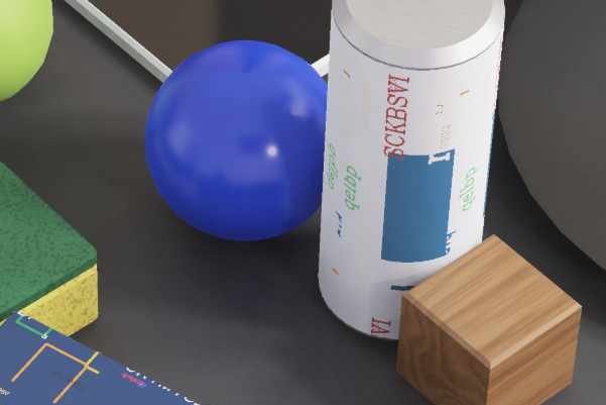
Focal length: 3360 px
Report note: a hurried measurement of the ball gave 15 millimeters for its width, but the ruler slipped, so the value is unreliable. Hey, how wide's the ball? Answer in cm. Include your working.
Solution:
Distance ≈ 110.3 cm
Edges: (146, 135), (324, 144)
Span in the image = sqrt((324 - 146)^2 + (144 - 135)^2) = 178 px
True span = distance * span in the image / focal length = 110.3 * 178 / 3360 = 5.8 cm
